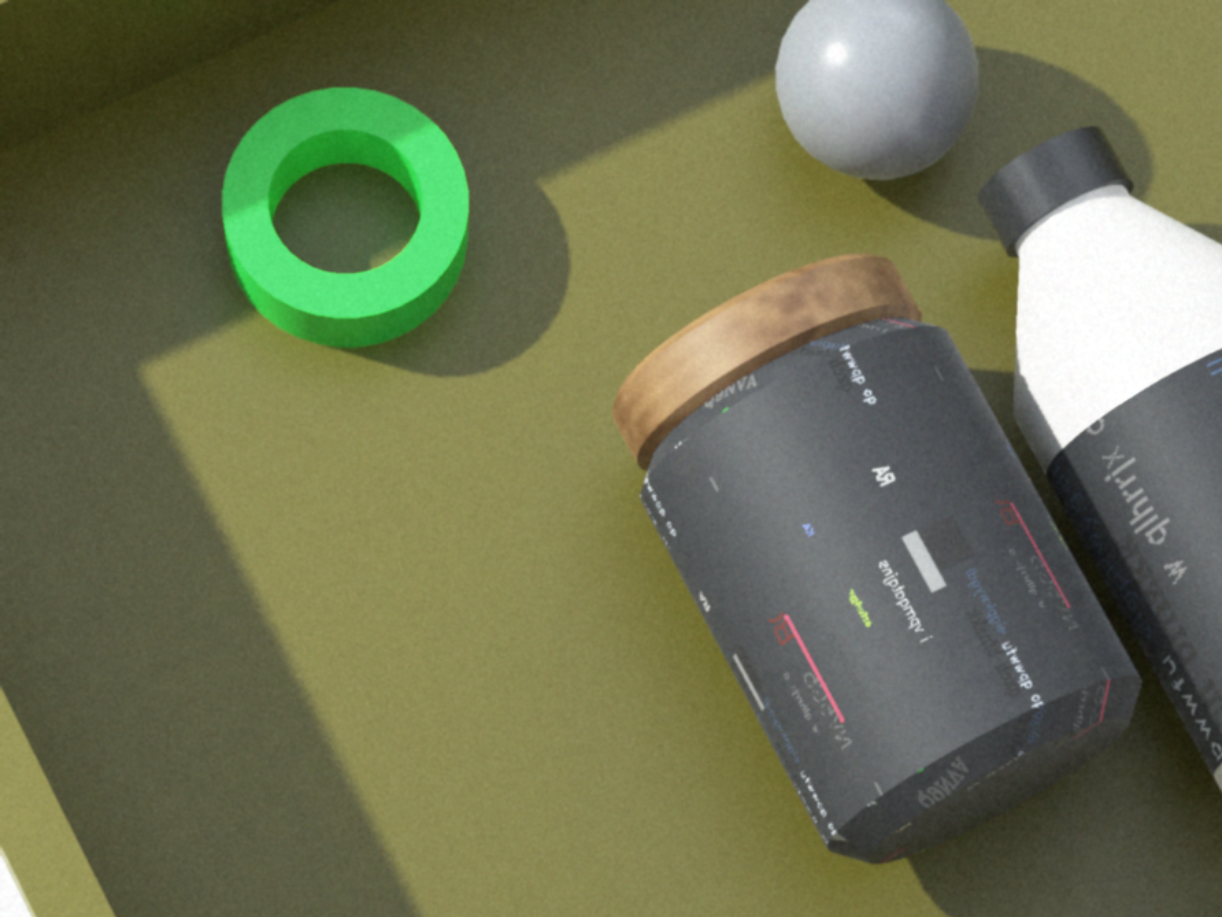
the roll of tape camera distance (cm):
93.9
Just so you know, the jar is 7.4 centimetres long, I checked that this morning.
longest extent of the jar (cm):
7.4
